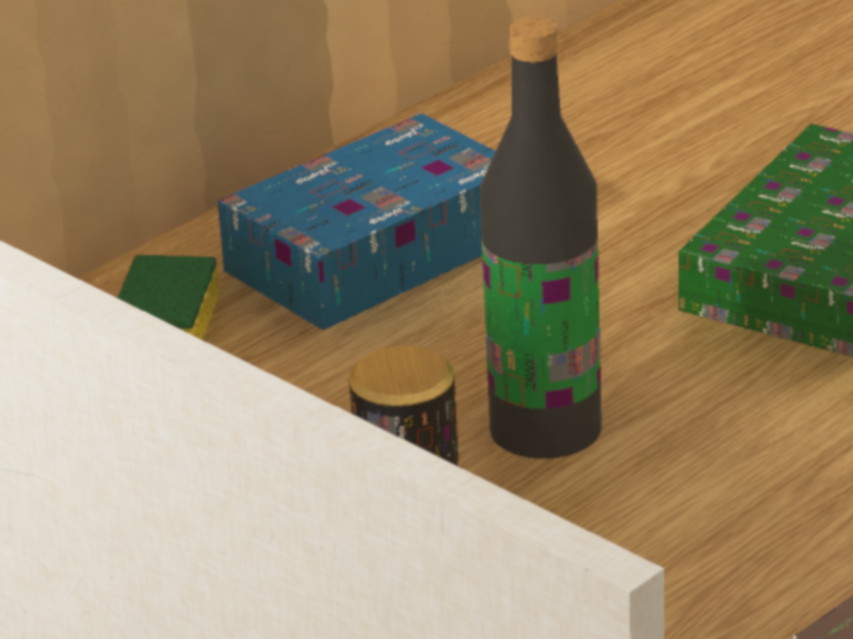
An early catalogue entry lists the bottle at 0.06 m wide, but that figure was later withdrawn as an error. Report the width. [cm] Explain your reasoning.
Distance ≈ 204.6 cm
Edge pixels: (482, 238), (597, 236)
Apparent span = √((597 − 482)² + (238 − 236)²) = 115 px
Focal length ≈ 3170 px
True span = distance × apparent span ÷ focal length = 204.6 × 115 ÷ 3170 = 7.4 cm
